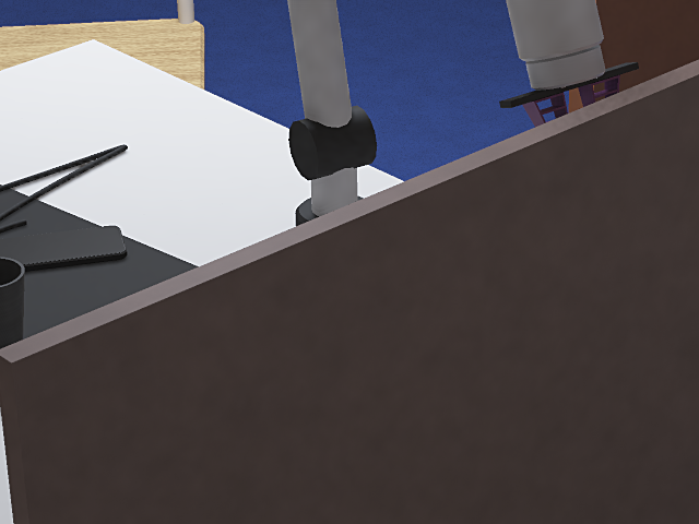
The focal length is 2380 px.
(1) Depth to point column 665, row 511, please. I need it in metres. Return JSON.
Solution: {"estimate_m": 2.05}
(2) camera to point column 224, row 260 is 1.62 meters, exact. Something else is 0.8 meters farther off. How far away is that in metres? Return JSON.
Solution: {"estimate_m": 2.42}
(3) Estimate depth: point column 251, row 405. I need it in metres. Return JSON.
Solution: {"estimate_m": 1.66}
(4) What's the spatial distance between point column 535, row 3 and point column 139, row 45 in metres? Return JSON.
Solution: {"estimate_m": 2.11}
